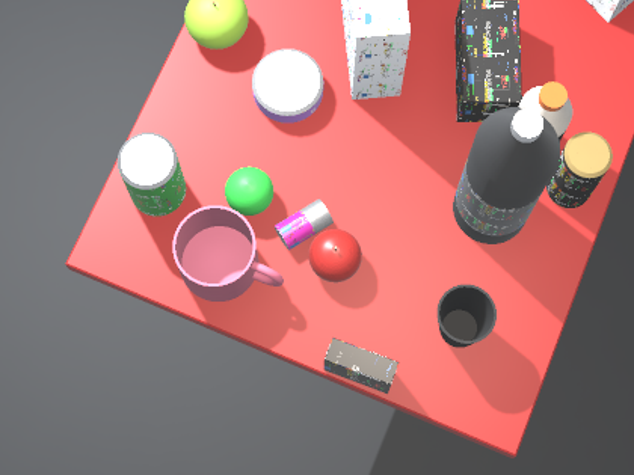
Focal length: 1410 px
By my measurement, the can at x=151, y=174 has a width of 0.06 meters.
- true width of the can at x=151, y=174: 0.06 meters.
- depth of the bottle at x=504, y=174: 1.36 meters.
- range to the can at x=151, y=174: 1.48 meters.
